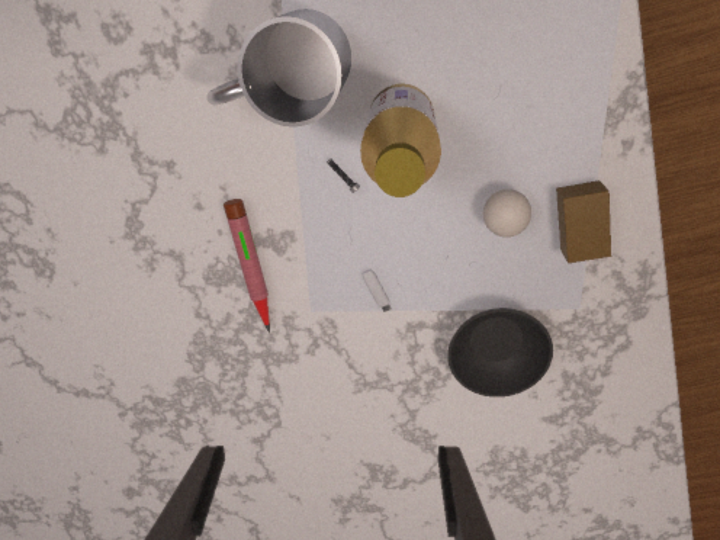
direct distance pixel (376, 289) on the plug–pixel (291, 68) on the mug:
0.203 metres
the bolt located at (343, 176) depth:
0.534 metres
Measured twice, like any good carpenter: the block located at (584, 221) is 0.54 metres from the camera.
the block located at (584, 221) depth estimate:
0.54 metres
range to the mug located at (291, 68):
0.529 metres
